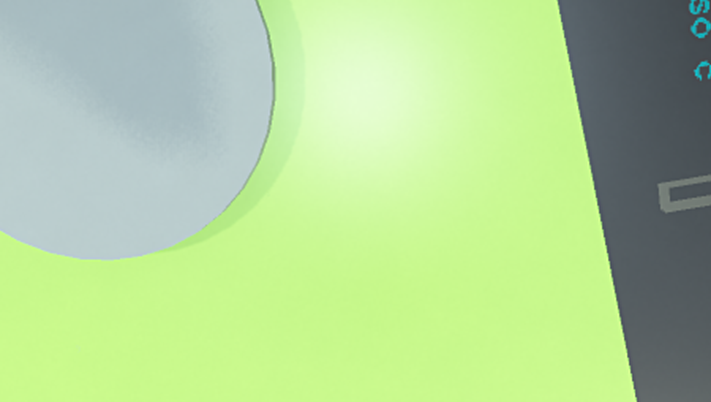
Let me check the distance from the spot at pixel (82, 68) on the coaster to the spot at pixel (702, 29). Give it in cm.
14 cm
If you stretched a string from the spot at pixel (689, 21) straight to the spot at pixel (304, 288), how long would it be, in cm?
10.9 cm
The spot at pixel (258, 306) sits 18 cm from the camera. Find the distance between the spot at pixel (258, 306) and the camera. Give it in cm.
18 cm
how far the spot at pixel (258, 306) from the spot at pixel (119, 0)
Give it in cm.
7.6 cm
